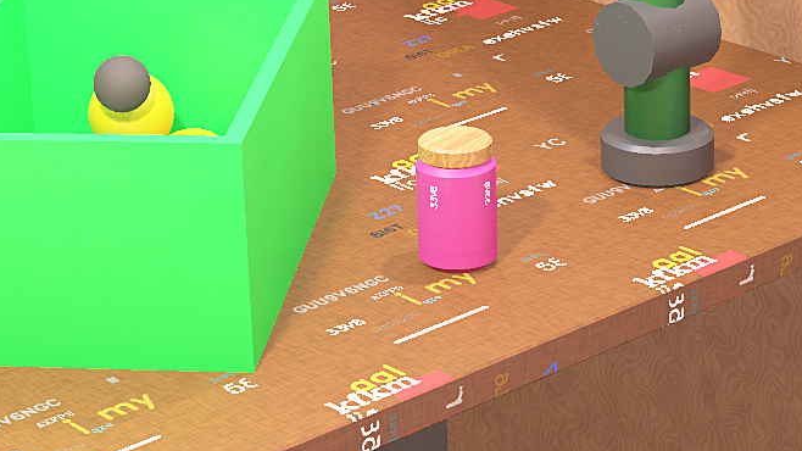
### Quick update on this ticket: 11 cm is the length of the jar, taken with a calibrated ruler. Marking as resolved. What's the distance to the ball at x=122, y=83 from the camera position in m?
Around 2.19 metres

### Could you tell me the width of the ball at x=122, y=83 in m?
Around 0.04 metres

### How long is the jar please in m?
0.11 metres

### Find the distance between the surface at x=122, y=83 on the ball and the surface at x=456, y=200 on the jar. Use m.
Around 0.28 metres

